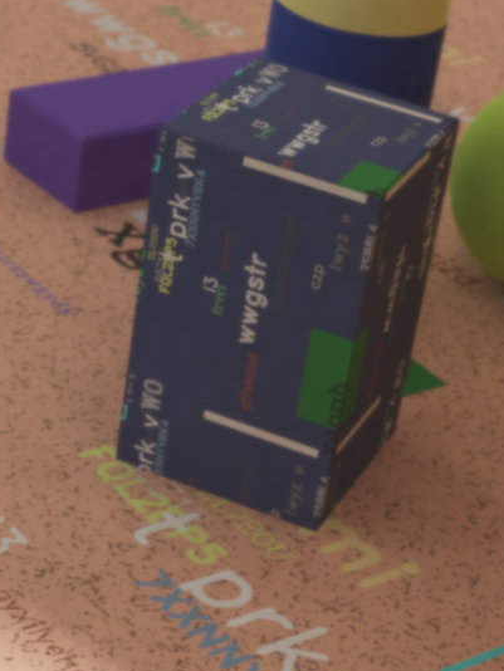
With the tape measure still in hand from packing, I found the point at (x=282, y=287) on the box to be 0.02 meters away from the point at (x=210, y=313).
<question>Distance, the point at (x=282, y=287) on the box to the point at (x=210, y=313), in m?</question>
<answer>0.02m</answer>
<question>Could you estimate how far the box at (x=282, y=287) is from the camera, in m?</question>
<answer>roughly 0.459m</answer>
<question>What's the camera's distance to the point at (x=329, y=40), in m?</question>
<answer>roughly 0.534m</answer>
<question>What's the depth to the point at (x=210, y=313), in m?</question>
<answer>roughly 0.469m</answer>
